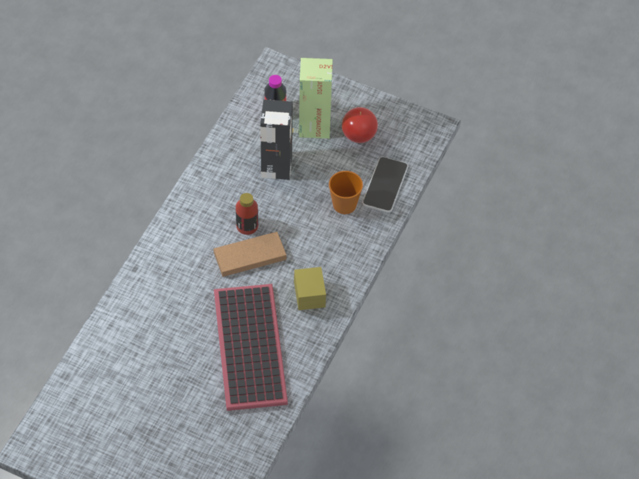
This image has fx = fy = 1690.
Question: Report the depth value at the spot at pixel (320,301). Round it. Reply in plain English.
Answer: Maybe 3.7 m.

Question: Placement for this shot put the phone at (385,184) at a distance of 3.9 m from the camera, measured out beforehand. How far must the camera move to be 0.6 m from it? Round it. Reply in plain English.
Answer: That would be 3.3 m.

